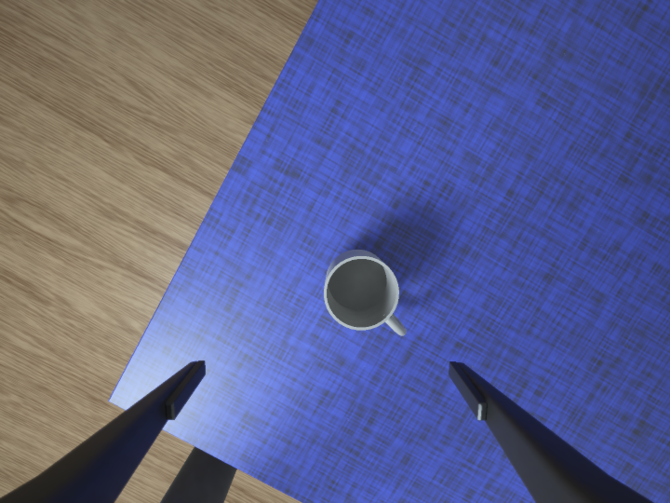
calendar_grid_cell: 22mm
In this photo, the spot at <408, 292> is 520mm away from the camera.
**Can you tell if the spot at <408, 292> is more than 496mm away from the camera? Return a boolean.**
true

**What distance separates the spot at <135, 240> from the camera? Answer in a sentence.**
The range from the camera to the spot at <135, 240> is 1438mm.

